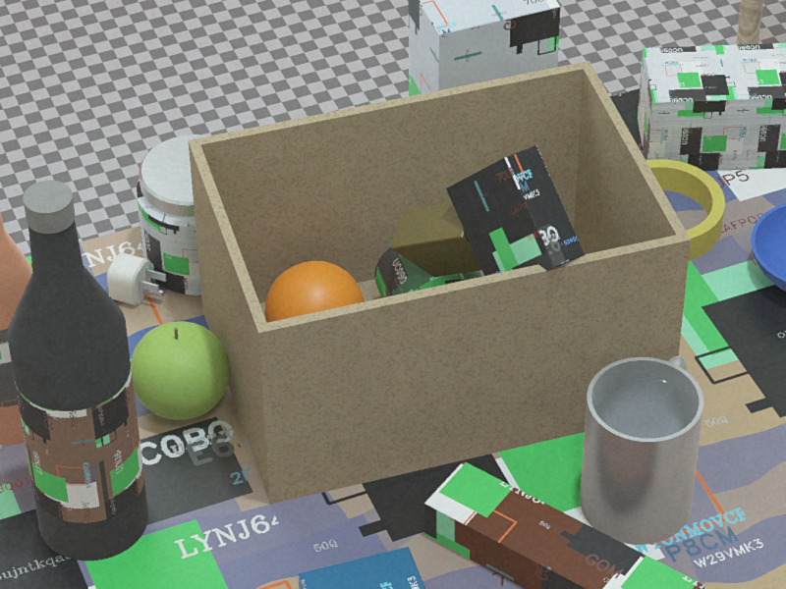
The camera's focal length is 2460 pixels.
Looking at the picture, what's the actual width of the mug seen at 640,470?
Something like 0.08 m.
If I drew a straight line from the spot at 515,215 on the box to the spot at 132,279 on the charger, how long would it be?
Around 0.34 m, point to point.
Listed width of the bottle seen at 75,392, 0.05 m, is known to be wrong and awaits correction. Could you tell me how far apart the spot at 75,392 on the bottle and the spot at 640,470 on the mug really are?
Roughly 0.38 m in a straight line.
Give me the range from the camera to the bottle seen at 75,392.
I'd say 1.56 m.
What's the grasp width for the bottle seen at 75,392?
The bottle seen at 75,392: about 0.07 m.
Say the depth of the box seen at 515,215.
The box seen at 515,215 sits about 1.64 m away.
